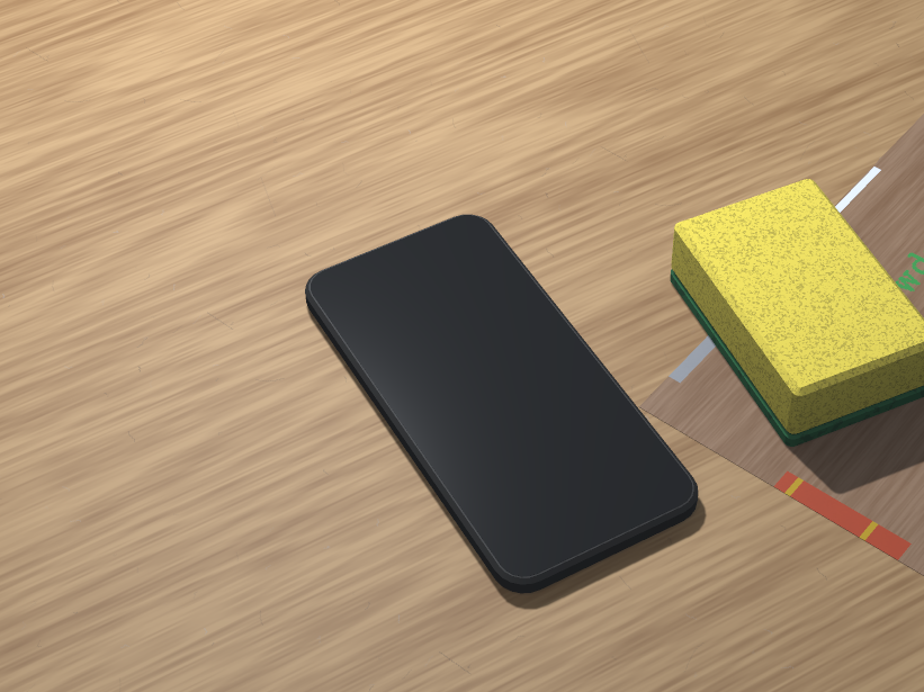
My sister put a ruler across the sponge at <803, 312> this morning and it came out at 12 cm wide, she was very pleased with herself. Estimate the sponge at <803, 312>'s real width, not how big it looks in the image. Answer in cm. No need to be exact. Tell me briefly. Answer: Width-wise, the sponge at <803, 312> comes in at 12 cm.
